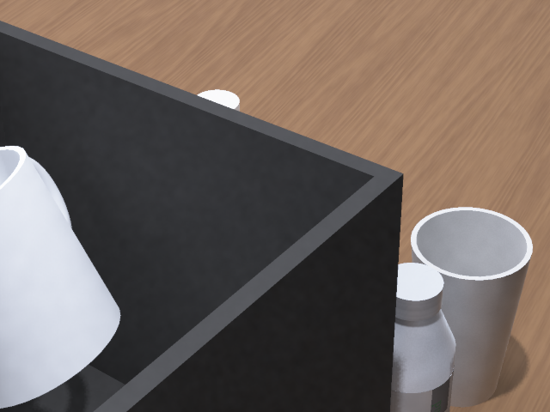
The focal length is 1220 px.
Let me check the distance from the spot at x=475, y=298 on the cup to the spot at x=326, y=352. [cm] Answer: It's about 16.1 centimetres.
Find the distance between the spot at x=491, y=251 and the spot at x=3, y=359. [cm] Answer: approx 30 centimetres
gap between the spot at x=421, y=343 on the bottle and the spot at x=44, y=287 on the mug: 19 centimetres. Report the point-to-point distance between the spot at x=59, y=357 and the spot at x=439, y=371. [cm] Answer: It comes to 19.2 centimetres.
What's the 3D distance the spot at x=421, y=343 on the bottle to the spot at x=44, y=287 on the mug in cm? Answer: Based on your figure, 19 centimetres.
